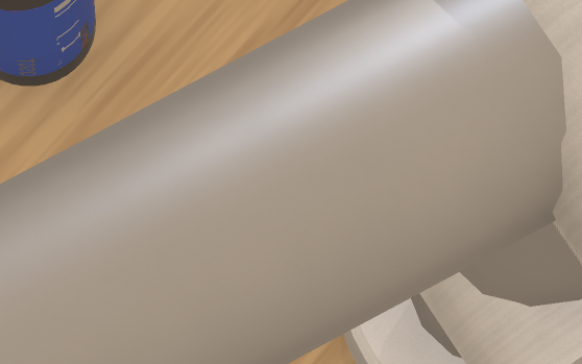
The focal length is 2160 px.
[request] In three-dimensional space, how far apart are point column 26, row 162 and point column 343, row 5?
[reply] ~439 mm
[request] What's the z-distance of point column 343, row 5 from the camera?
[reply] Approximately 591 mm.
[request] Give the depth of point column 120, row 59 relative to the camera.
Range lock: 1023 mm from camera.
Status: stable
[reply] Depth: 1023 mm.
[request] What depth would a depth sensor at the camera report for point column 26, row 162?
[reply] 1007 mm from the camera.
